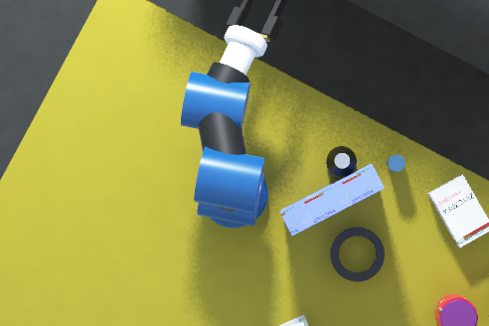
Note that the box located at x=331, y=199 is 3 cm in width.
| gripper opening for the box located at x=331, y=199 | 3 cm |
